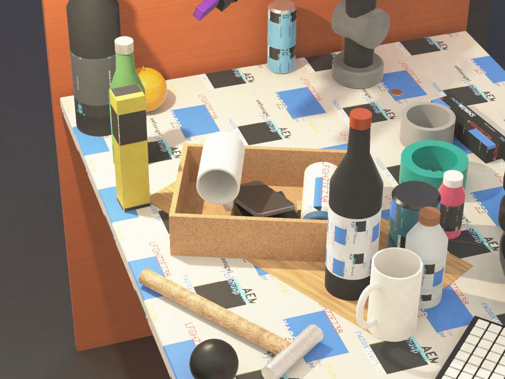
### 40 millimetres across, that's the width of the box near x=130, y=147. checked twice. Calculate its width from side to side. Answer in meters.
0.04 m.

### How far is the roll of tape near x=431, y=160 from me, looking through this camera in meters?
1.65 m.

